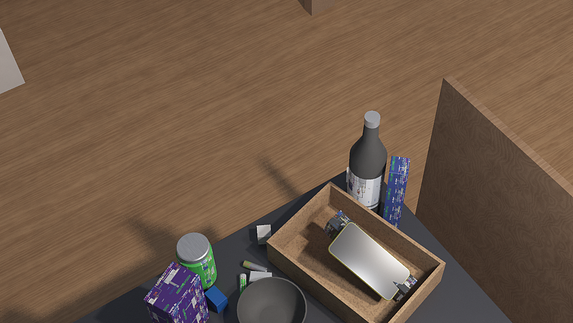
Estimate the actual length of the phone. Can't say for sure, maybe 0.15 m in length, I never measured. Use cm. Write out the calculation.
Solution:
Distance from the camera ≈ 145.1 cm
Opposite edges: (338, 234), (392, 281)
Size in pixels = √((392 − 338)² + (281 − 234)²) = 72 px
Focal length ≈ 740 px
Real size = distance from the camera × size in pixels / focal length = 145.1 × 72 / 740 = 14.1 cm
